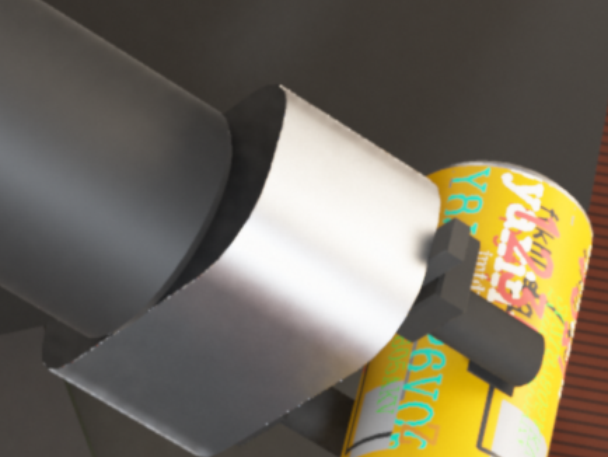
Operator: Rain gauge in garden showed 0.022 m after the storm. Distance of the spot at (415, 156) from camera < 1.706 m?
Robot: yes
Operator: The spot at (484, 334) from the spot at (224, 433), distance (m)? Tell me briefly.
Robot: Roughly 0.074 m.
